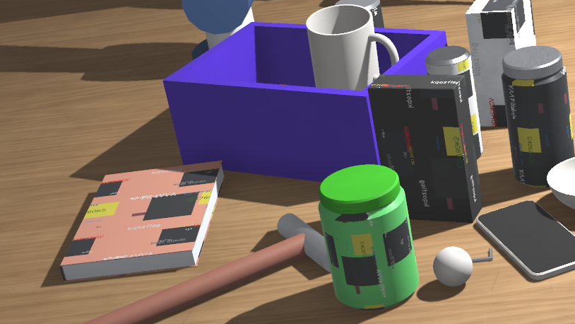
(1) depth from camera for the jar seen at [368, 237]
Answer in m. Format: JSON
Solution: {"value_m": 1.26}
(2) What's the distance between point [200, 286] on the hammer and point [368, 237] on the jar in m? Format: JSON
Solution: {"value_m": 0.21}
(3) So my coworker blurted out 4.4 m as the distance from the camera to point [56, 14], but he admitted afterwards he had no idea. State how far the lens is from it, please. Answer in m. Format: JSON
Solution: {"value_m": 2.42}
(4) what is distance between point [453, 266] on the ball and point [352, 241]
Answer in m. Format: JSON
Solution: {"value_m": 0.11}
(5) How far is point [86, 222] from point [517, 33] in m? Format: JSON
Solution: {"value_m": 0.56}
